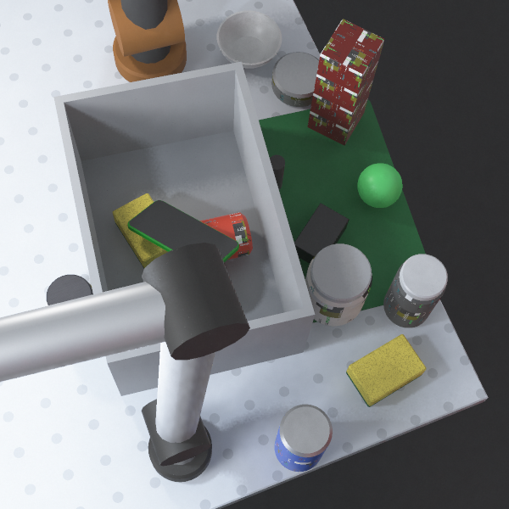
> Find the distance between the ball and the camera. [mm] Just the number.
1325
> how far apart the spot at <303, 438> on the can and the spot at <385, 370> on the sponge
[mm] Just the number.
187
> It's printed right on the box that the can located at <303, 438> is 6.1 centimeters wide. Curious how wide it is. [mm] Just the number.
61
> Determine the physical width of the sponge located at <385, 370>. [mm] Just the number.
59
